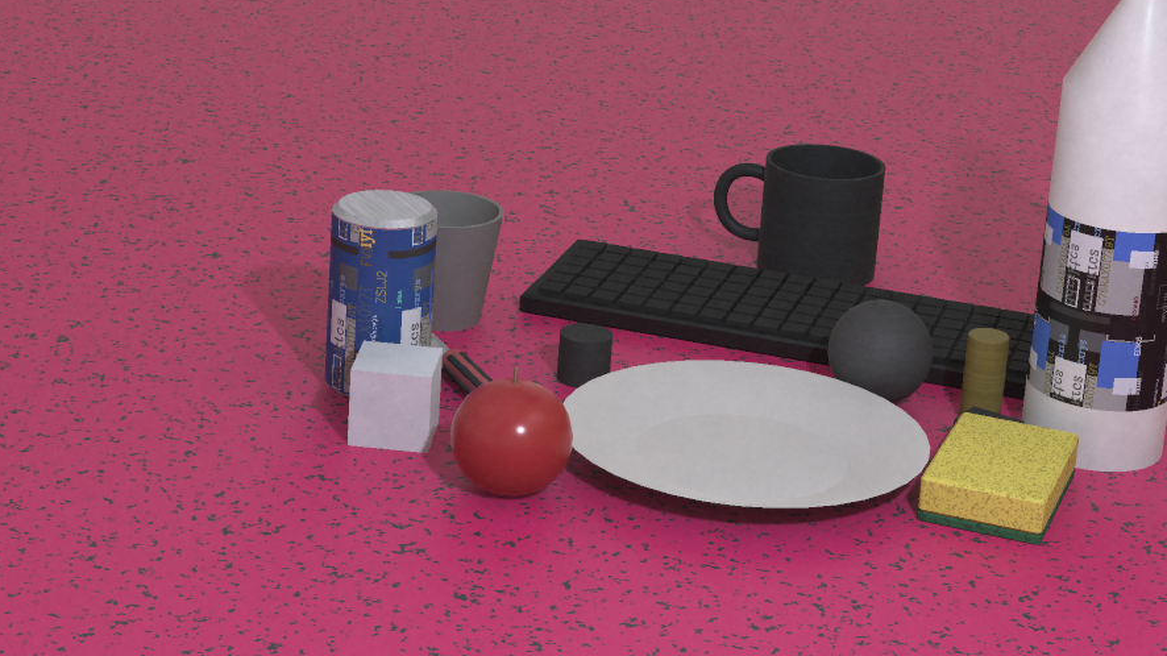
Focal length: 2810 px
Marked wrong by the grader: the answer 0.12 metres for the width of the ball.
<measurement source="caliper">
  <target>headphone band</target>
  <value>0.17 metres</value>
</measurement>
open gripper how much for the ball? About 0.07 metres.
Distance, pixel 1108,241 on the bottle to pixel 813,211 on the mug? About 0.34 metres.
